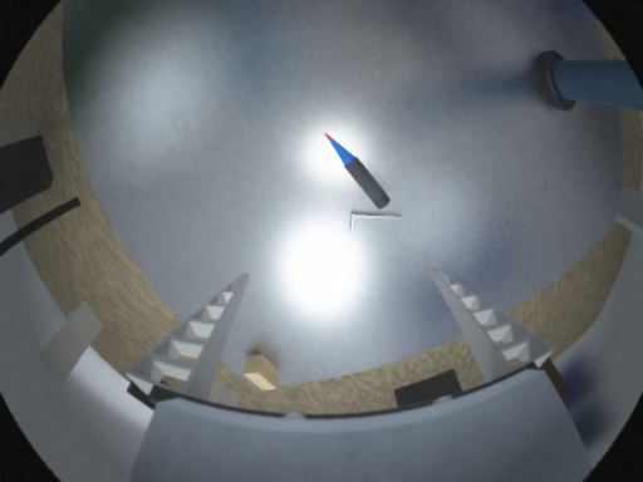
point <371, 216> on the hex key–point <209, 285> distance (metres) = 0.225
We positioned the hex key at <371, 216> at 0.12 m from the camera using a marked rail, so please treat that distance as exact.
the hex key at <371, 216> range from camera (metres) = 0.12
